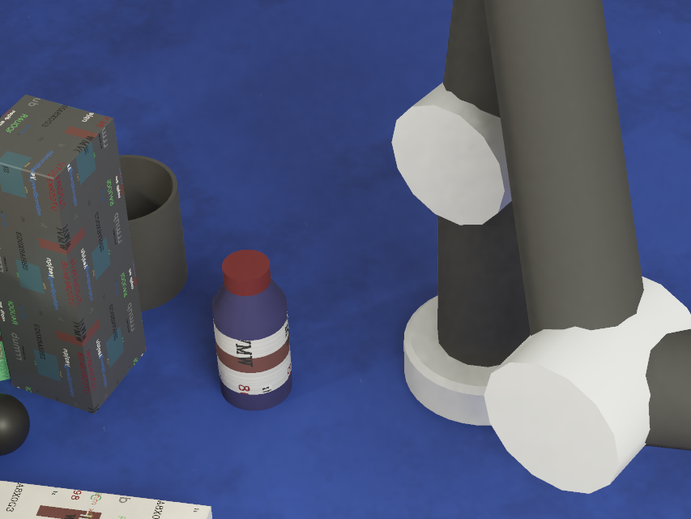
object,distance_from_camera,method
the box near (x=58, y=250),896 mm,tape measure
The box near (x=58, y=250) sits 896 mm from the camera.
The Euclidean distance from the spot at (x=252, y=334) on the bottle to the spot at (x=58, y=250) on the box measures 113 mm.
